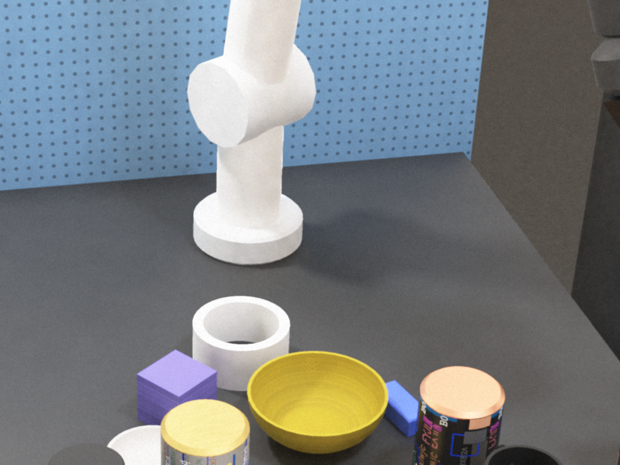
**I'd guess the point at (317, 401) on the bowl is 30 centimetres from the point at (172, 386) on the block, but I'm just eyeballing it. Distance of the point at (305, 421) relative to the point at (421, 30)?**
60 centimetres

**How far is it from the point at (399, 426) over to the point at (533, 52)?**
314 centimetres

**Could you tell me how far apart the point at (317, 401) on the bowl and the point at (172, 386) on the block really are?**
15 centimetres

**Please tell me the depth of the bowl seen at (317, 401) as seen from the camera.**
143 centimetres

